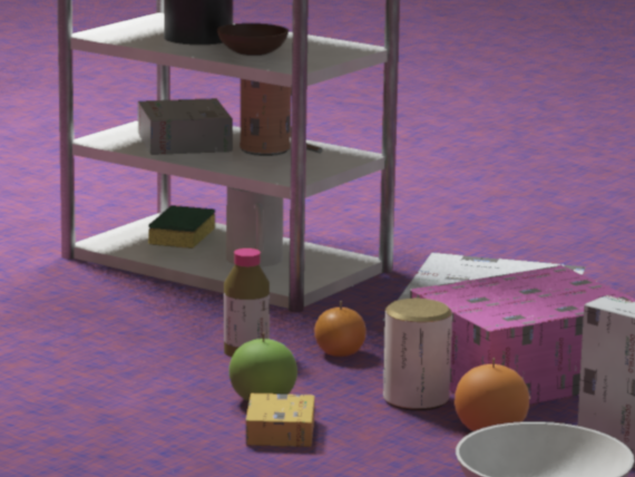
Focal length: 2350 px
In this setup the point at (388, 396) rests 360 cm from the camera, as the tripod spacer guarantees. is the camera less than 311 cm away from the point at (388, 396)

no

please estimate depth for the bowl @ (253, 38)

402 cm

